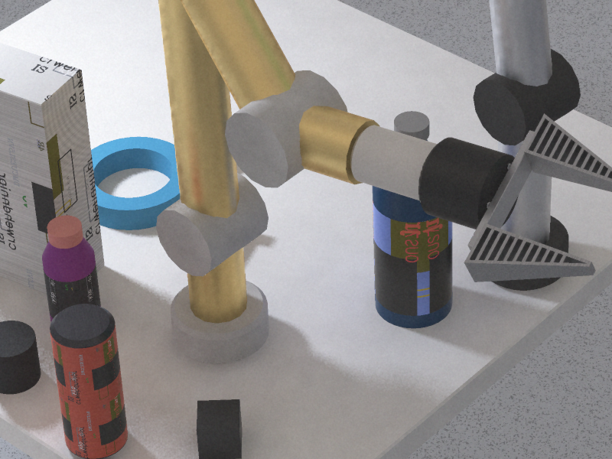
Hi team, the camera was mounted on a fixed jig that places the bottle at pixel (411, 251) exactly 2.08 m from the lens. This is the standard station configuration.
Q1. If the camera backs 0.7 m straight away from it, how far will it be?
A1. 2.78 m

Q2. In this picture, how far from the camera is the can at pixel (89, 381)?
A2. 1.96 m

